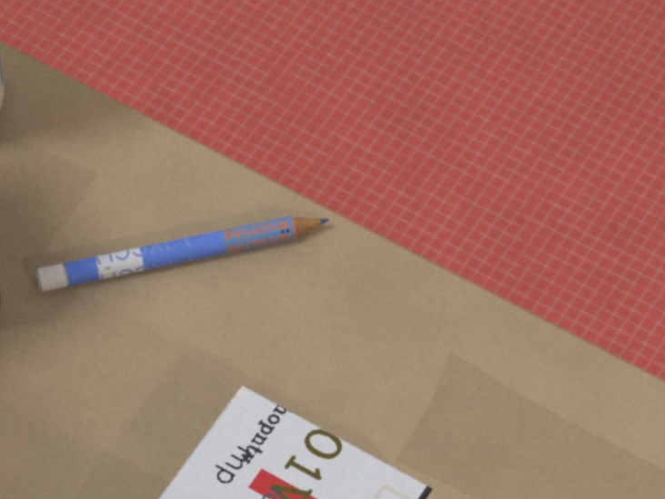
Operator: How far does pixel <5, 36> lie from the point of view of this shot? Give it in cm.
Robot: ~217.5 centimetres.
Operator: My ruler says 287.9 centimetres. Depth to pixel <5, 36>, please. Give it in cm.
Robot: 287.9 centimetres.
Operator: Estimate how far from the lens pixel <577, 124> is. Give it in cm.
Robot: ~282.7 centimetres.
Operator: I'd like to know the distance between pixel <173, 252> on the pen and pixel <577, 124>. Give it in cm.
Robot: ~151.7 centimetres.
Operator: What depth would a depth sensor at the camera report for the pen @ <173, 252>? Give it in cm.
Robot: ~135.2 centimetres.
